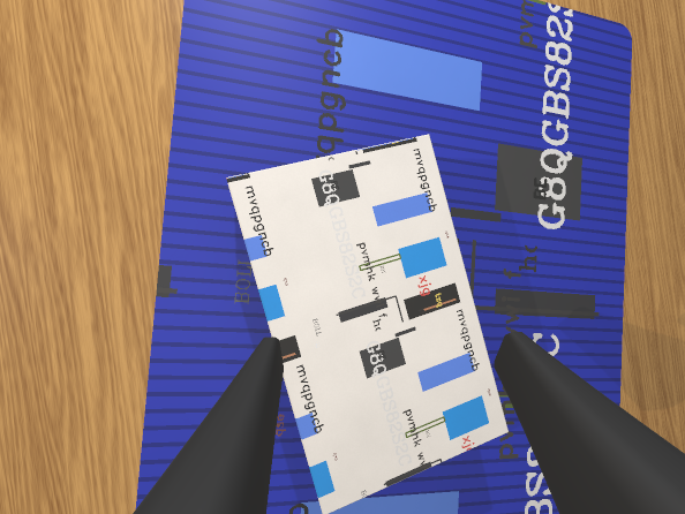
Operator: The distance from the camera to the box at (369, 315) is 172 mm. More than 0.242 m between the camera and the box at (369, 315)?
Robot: No
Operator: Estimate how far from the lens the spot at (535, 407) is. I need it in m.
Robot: That's 0.079 m.
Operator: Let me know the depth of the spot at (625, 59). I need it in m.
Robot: The camera is 0.269 m from the spot at (625, 59).
